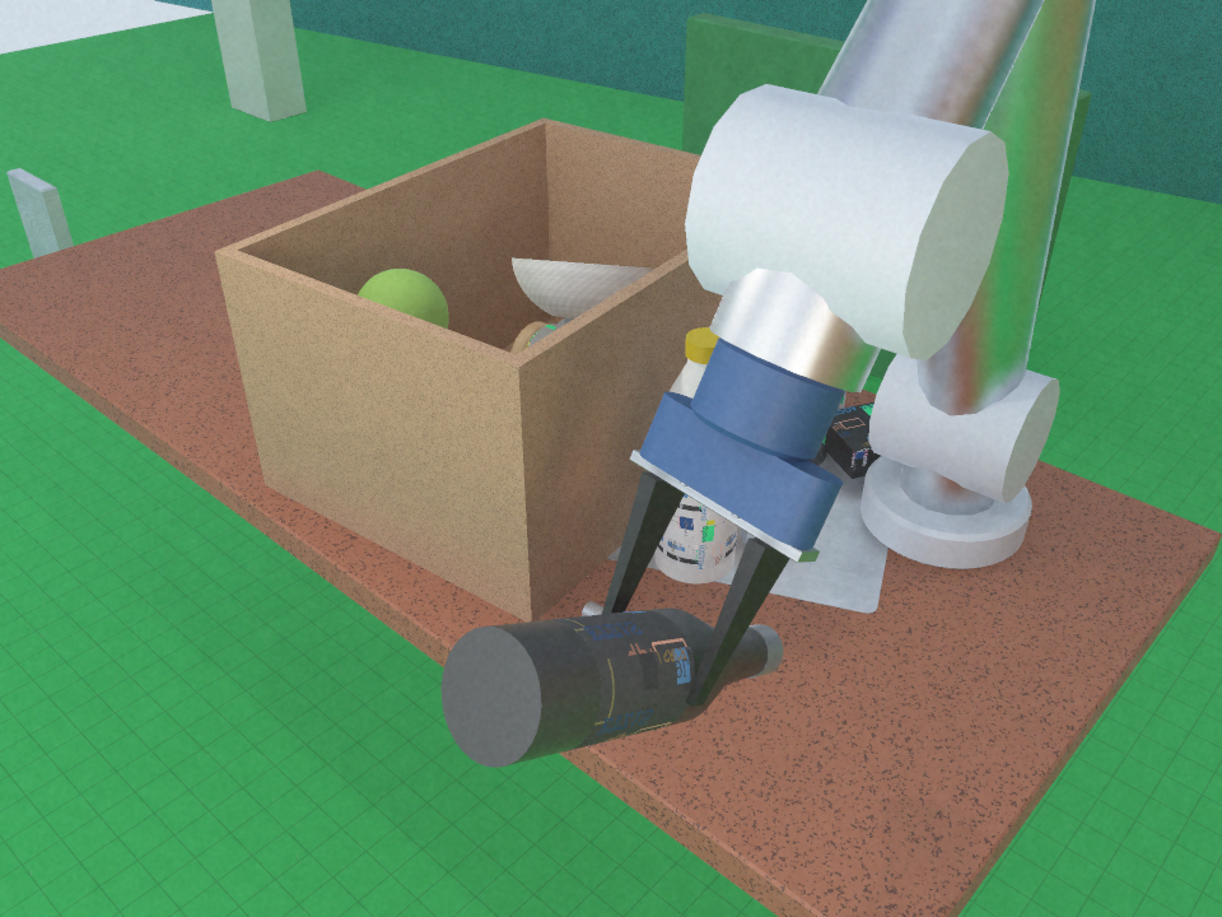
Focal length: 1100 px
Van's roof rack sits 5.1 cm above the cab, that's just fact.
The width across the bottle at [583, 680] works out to 5.7 cm.
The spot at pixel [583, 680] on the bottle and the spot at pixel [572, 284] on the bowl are 46.5 cm apart.
